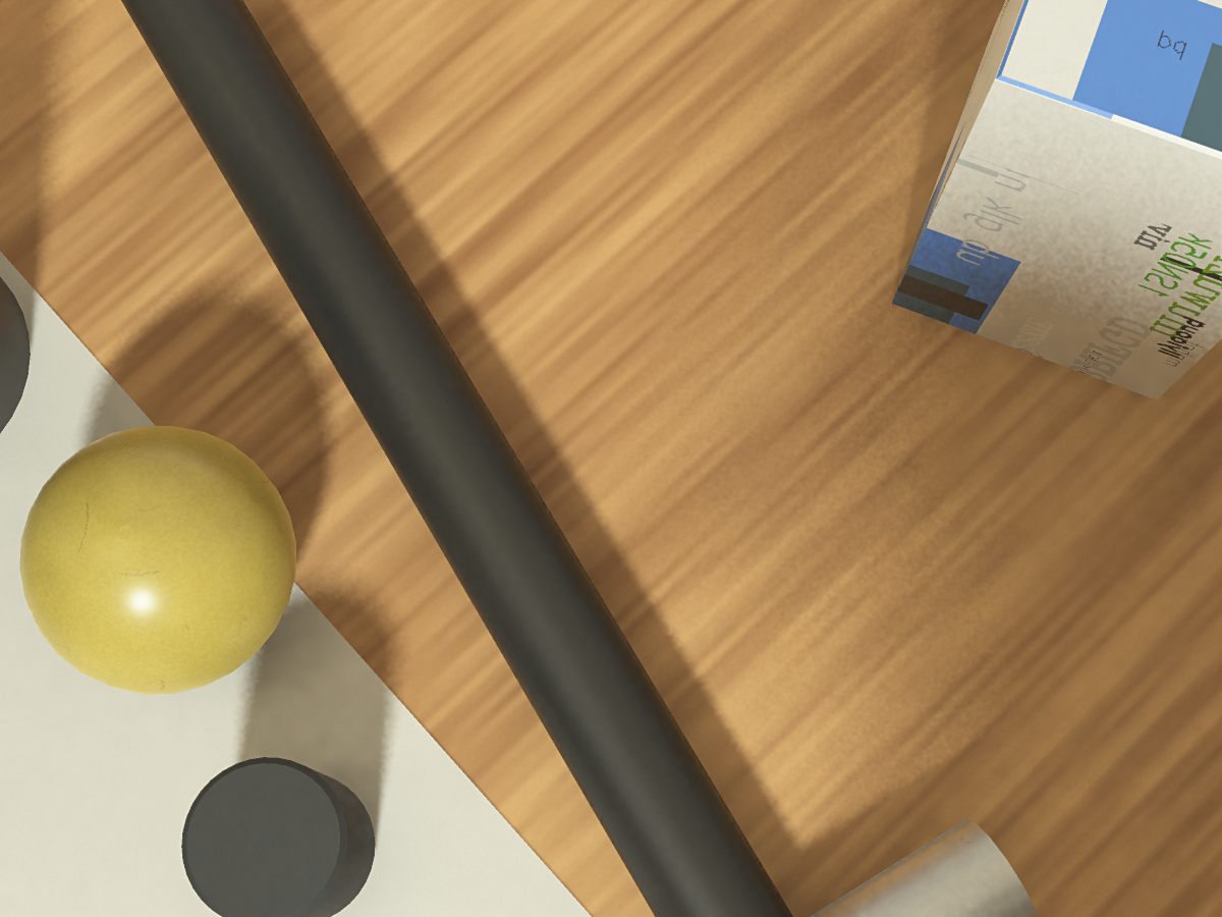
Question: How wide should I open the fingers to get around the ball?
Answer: 55 mm

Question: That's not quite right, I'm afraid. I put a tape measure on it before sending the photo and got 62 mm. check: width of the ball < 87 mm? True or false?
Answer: true

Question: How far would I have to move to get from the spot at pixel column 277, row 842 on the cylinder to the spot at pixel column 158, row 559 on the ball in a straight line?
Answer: 68 mm

